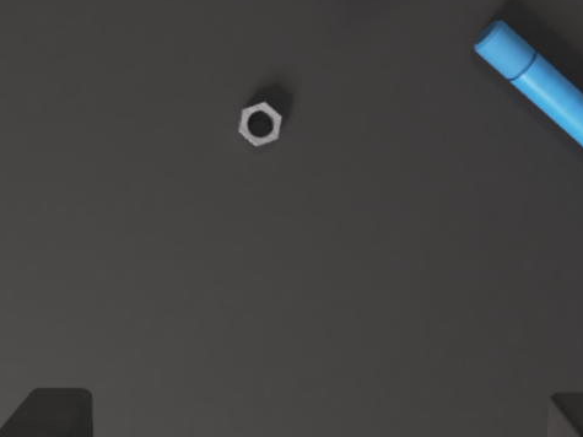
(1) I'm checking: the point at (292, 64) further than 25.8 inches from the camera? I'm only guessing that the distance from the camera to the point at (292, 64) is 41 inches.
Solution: no
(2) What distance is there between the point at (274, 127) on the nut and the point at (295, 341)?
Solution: about 2.3 inches
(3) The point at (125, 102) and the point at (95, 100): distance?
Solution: about 0.3 inches
